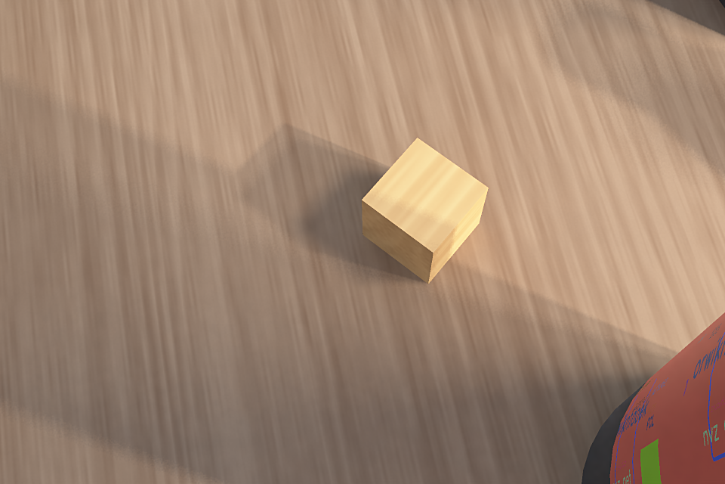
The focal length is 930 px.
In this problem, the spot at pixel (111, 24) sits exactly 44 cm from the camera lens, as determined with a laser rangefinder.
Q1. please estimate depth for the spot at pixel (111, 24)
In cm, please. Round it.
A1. 44

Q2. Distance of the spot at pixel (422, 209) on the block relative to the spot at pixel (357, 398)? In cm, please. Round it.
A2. 8

